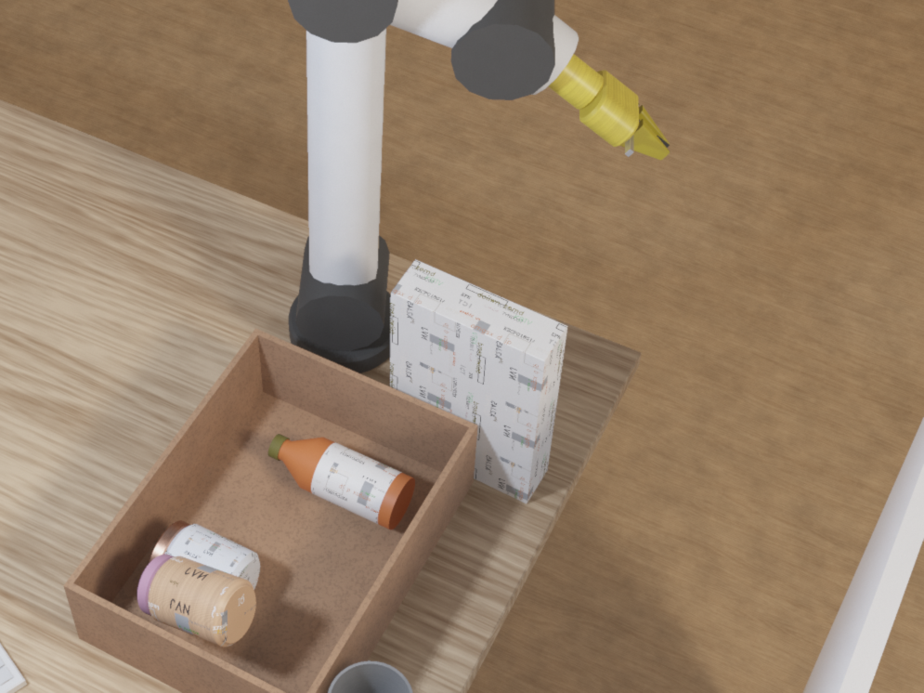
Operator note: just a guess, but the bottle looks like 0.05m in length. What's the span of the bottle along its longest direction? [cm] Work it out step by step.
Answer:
Depth: about 195.2 cm
Edges: (270, 443), (408, 506)
Apparent size = sqrt((408 - 270)^2 + (506 - 443)^2) = 152 px
Focal length: about 1650 px
Real size = depth * apparent size / focal length = 195.2 * 152 / 1650 = 18.0 cm
